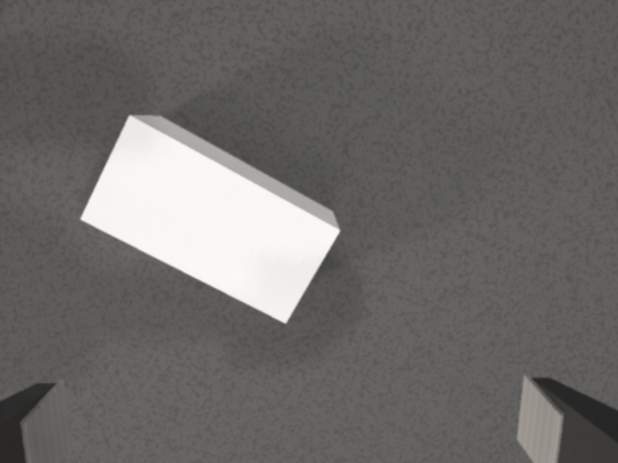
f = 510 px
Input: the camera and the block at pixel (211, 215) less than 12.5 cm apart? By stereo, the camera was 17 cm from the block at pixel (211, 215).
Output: nope
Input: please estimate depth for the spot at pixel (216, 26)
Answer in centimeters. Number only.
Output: 19.1
